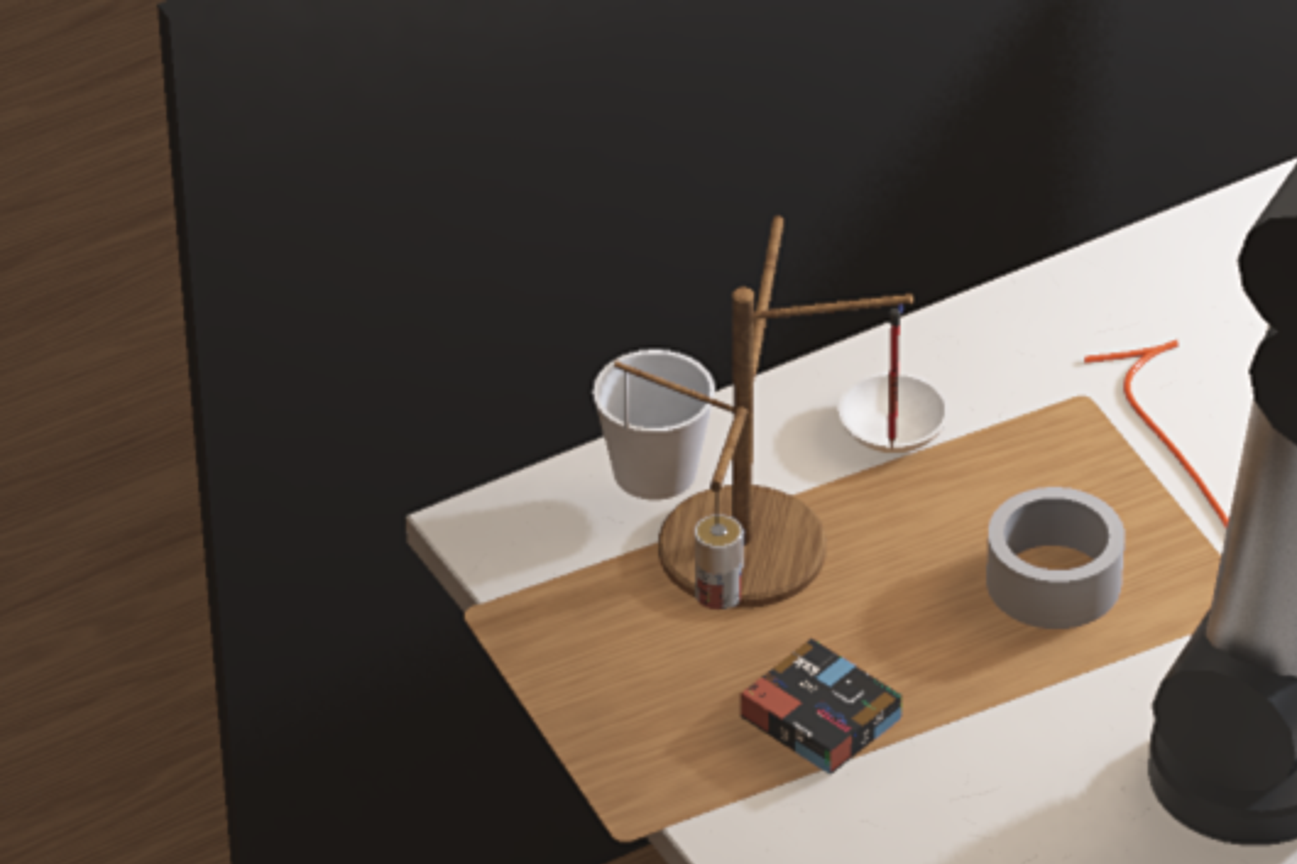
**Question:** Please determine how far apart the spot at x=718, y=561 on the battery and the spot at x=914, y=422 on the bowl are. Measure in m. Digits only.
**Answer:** 0.35

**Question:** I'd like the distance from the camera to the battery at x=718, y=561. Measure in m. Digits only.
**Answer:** 3.98

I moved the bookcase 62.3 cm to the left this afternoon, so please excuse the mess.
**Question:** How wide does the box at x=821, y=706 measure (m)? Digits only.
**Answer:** 0.09

